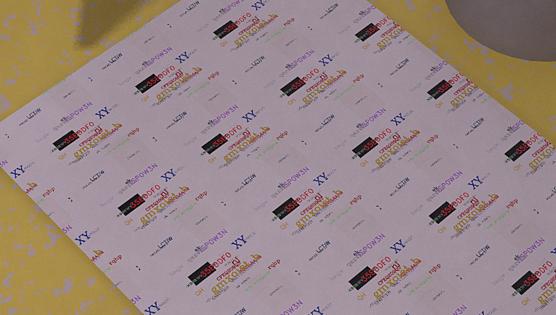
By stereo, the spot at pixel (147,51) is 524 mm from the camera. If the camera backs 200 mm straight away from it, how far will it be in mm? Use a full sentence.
That would be 724 mm.

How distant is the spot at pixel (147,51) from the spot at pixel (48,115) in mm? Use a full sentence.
Going straight from the spot at pixel (48,115) to the spot at pixel (147,51) covers 46 mm.

